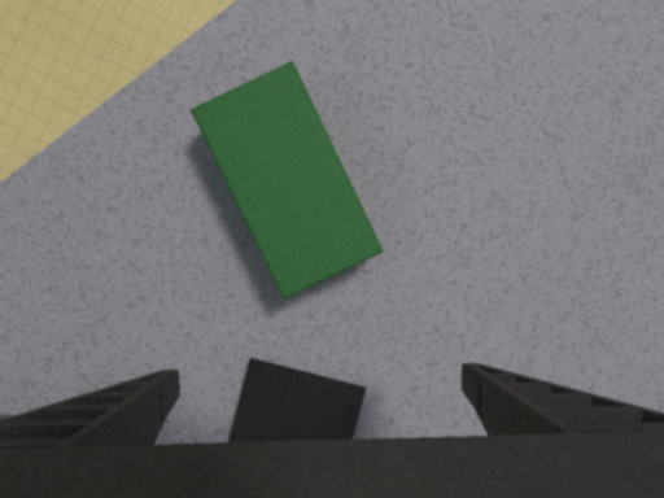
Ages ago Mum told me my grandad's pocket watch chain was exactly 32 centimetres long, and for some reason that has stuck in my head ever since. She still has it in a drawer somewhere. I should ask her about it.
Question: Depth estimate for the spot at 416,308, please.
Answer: 21.5 centimetres

